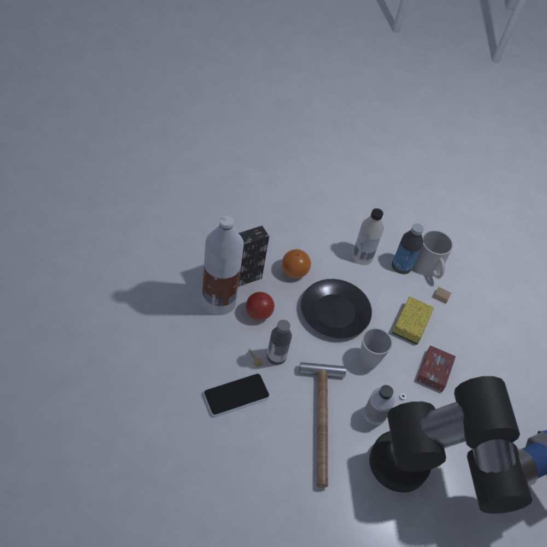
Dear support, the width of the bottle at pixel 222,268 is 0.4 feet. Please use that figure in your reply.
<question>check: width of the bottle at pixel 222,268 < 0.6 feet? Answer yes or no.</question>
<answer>yes</answer>
